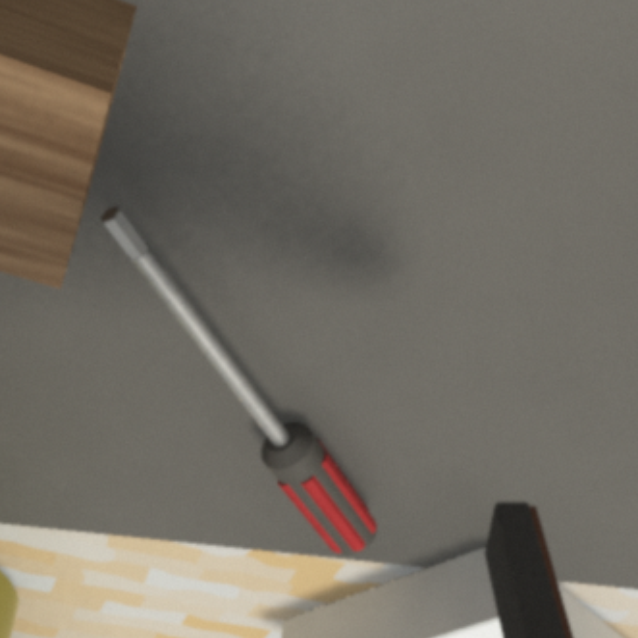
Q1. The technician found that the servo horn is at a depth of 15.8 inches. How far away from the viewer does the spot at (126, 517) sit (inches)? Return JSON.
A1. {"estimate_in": 10.2}

